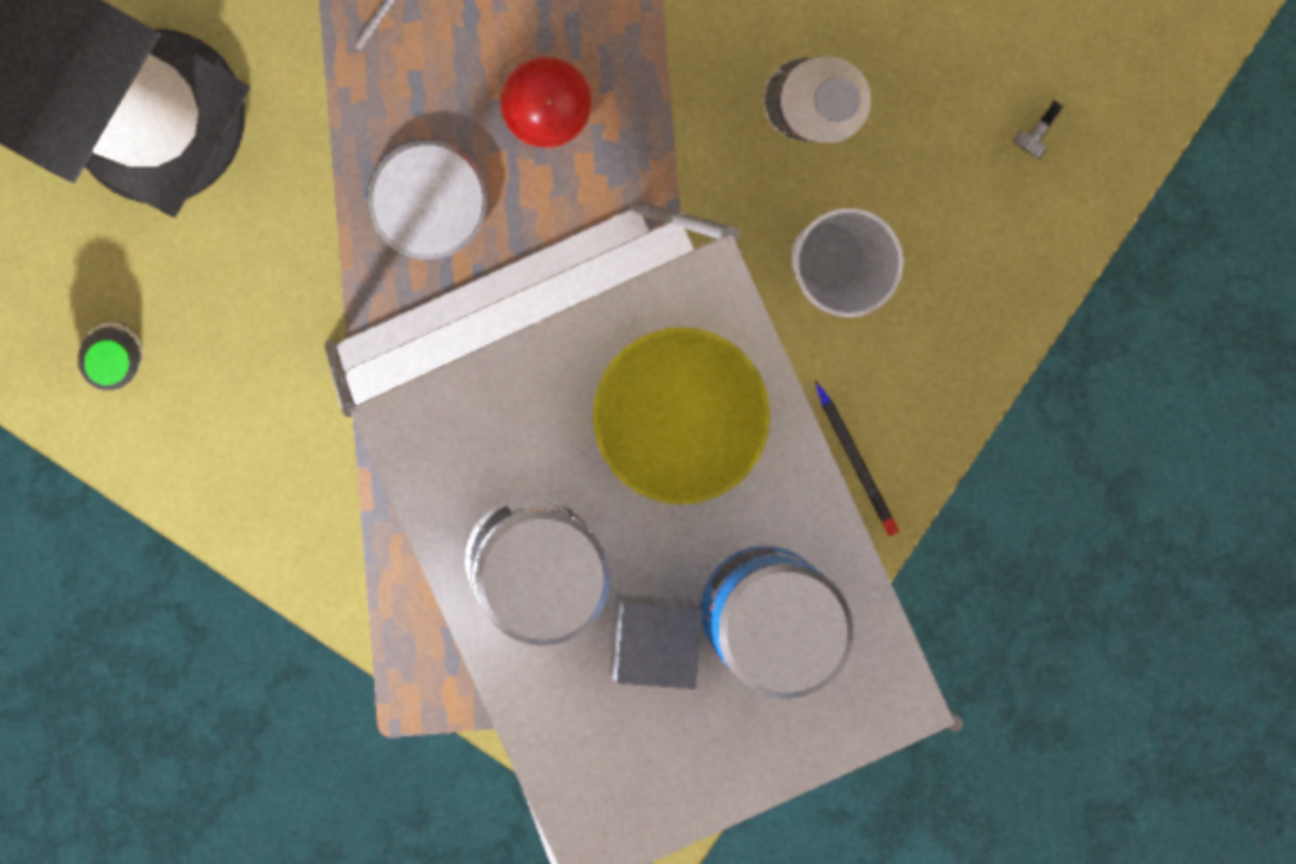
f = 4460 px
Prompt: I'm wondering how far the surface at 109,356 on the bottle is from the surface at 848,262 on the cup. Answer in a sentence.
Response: In the real scene, the surface at 848,262 on the cup and the surface at 109,356 on the bottle are separated by 54 cm, point to point.

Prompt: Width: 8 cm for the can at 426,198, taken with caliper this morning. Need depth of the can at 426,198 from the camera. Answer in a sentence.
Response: The distance between the lens and the can at 426,198 is 300 cm.

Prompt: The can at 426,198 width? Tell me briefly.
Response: Edge to edge, the can at 426,198 spans 8 cm.

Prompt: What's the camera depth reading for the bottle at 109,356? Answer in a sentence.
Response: Relative to the camera, the bottle at 109,356 sits at a depth of 290 cm.

